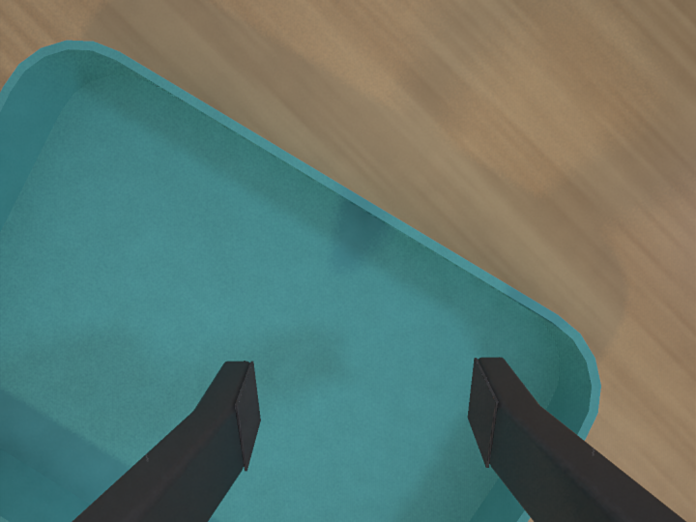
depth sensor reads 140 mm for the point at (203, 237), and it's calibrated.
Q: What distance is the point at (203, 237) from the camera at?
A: 140 mm
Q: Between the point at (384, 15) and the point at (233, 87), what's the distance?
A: 55 mm
